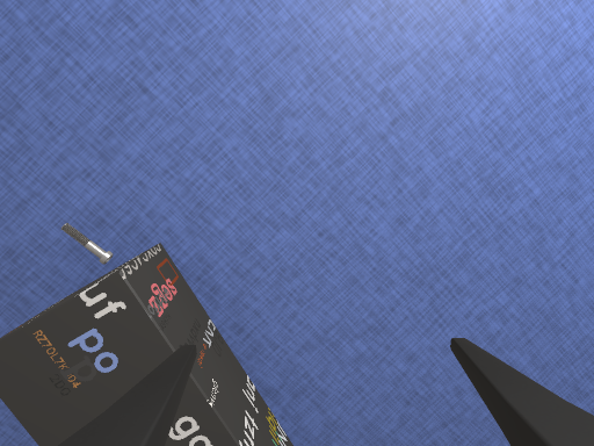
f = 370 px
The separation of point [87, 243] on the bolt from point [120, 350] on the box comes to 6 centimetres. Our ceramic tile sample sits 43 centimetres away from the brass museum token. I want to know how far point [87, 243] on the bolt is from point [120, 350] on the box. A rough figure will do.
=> 6 centimetres.
